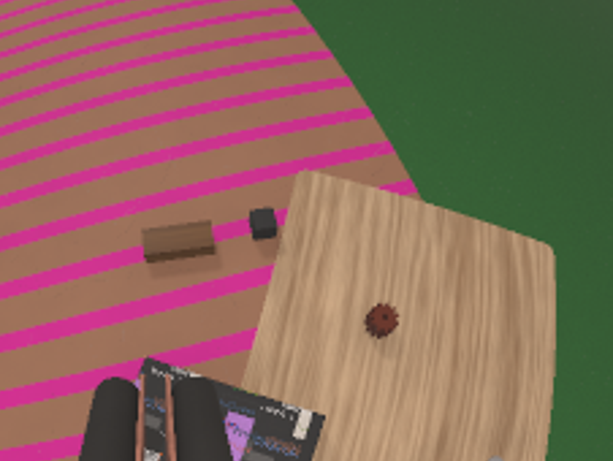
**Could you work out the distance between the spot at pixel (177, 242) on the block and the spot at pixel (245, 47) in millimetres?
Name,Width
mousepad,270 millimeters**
My estimate is 281 millimeters.

